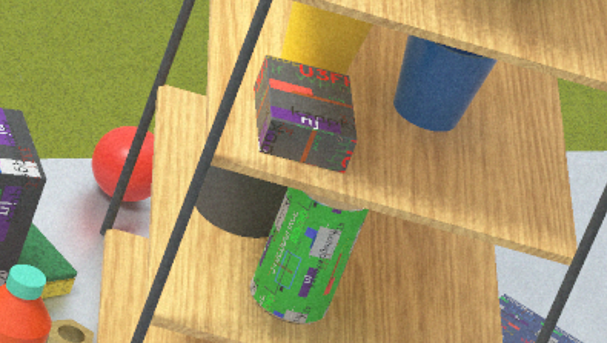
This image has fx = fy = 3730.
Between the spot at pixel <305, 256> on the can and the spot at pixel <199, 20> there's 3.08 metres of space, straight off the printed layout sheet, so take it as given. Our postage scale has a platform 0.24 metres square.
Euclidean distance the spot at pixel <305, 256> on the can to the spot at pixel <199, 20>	3.08 metres
